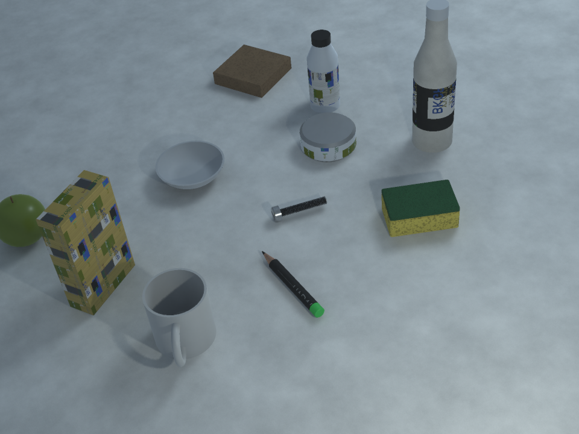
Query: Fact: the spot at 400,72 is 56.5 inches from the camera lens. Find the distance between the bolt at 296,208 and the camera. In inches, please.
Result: 47 inches
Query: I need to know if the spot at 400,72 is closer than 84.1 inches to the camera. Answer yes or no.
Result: yes
